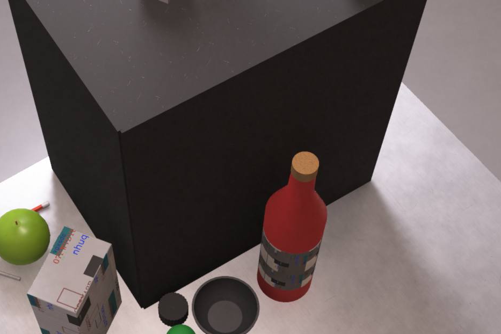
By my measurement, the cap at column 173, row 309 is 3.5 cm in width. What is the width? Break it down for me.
Physical size = 3.5 cm (as stated)
There's nothing to calculate: the width is 3.5 cm.
